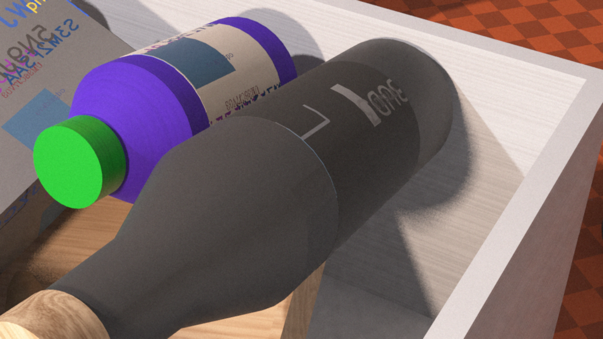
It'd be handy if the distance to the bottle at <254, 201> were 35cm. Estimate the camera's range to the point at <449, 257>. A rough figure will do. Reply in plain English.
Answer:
Along the camera's viewing axis, the point at <449, 257> is 47cm out.
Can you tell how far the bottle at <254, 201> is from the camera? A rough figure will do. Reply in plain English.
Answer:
The bottle at <254, 201> is at a depth of 28cm.
